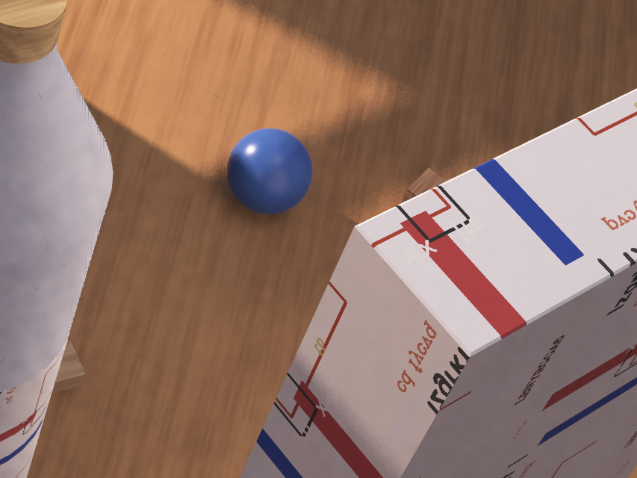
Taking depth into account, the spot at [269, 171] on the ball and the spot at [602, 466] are 0.235m apart.
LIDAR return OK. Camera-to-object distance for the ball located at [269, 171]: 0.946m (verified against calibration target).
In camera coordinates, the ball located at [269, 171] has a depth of 0.946m.
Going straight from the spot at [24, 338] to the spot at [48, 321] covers 0.01m.
